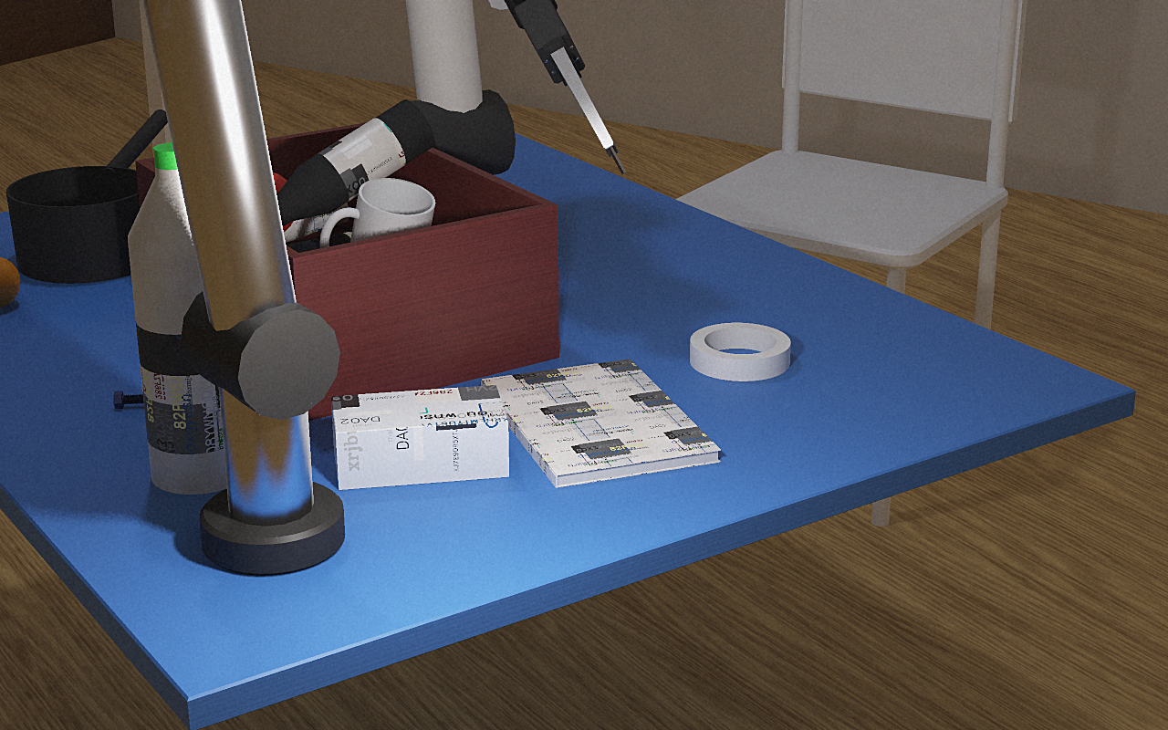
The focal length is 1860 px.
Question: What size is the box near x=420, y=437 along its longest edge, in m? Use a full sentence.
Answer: Along its longest axis, the box near x=420, y=437 measures 0.16 m.

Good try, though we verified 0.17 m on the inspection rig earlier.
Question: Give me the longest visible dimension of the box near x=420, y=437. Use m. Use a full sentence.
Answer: The longest visible dimension of the box near x=420, y=437 is 0.17 m.

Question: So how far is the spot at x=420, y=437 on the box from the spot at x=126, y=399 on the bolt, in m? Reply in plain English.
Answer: Straight-line distance, the spot at x=420, y=437 on the box to the spot at x=126, y=399 on the bolt: 0.39 m.

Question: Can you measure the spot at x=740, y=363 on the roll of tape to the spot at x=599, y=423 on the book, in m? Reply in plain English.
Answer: Straight-line distance, the spot at x=740, y=363 on the roll of tape to the spot at x=599, y=423 on the book: 0.22 m.

